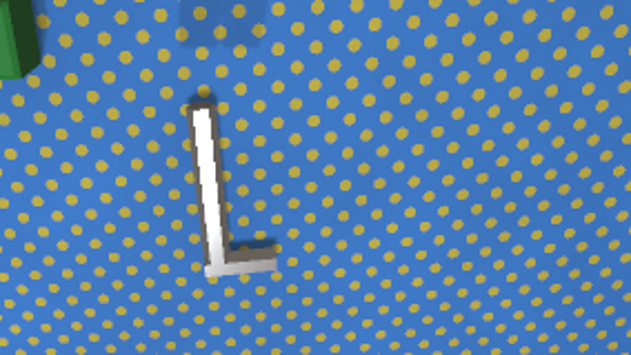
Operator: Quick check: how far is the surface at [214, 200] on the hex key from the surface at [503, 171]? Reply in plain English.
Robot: Straight-line distance, the surface at [214, 200] on the hex key to the surface at [503, 171]: 0.102 m.
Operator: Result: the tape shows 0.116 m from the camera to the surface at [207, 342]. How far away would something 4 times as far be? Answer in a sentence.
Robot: That would be 0.464 m.
